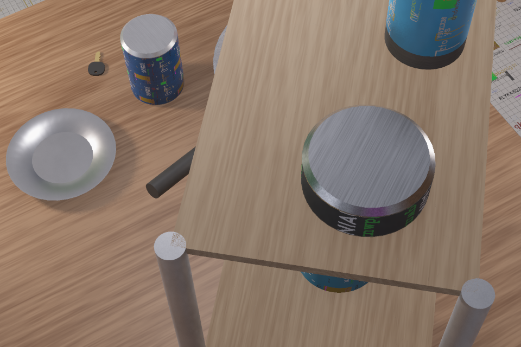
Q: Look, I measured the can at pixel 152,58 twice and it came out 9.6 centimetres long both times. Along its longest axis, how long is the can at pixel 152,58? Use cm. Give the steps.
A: Physical size = 9.6 cm (given)
No estimate is needed, so the answer is 9.6 cm.
